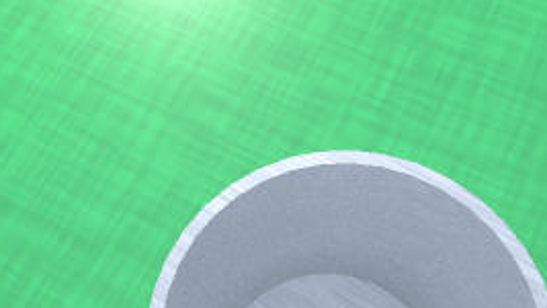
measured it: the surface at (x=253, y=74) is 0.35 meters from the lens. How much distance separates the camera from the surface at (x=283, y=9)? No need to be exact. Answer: 0.37 meters.
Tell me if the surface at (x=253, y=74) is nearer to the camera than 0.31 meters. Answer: no
